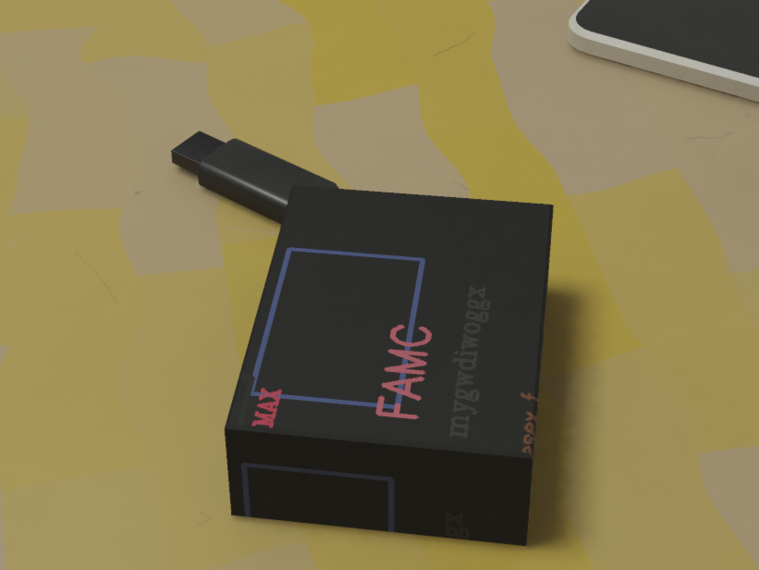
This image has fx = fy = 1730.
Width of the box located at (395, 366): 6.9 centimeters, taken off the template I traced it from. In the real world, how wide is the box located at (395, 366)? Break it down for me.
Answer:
Actual size = 6.9 cm, as given
There's nothing to calculate: the width is 6.9 cm.
